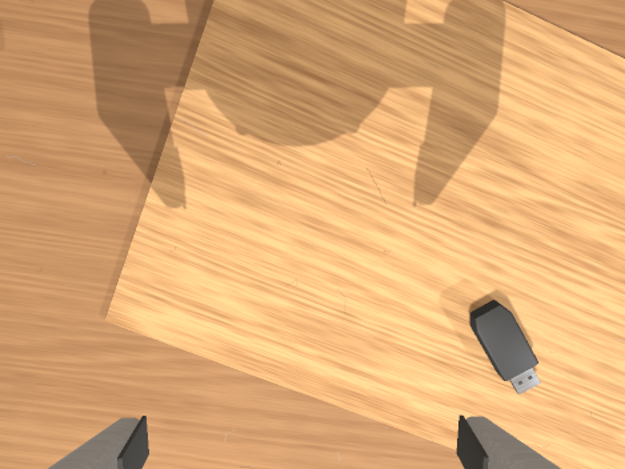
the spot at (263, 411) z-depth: 0.23 meters
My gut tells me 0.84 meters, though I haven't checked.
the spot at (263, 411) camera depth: 0.23 meters
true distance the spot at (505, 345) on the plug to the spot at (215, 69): 0.183 meters
